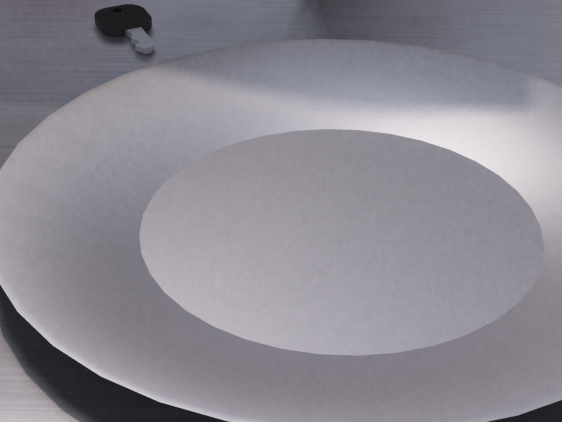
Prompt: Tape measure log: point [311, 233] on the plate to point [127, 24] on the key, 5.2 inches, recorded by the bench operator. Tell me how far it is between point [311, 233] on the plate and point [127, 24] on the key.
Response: Straight line: 5.2 inches.

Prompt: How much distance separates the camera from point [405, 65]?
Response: It's 18.9 inches away.

